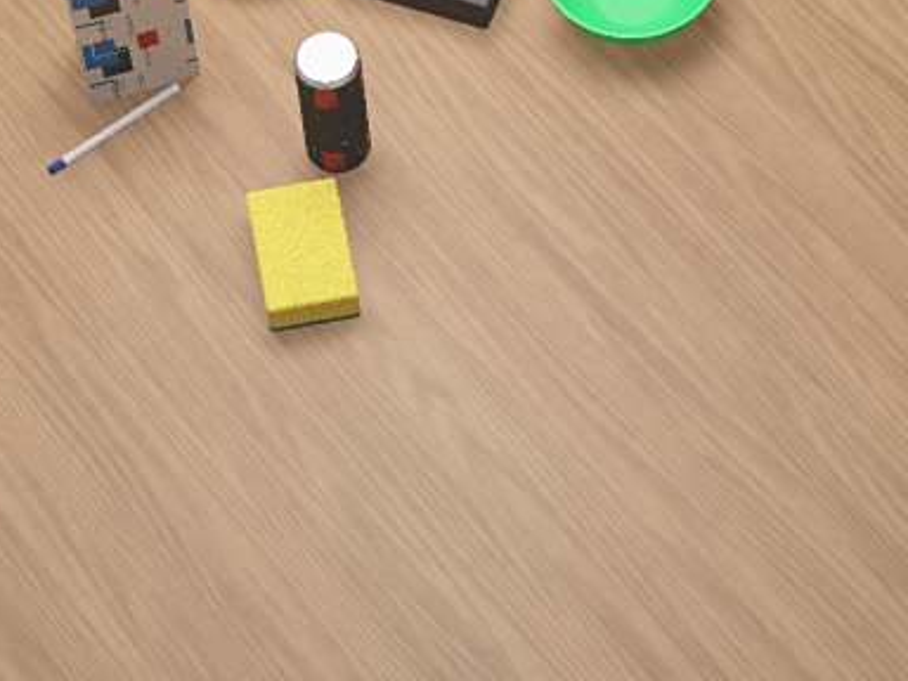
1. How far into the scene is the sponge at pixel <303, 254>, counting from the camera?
2.79 metres
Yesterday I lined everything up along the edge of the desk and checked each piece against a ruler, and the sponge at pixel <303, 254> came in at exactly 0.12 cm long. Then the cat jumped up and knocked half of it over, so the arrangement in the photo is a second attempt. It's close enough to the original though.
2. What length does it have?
It looks closer to 0.12 metres, so I'd double-check that 0.12 cm.
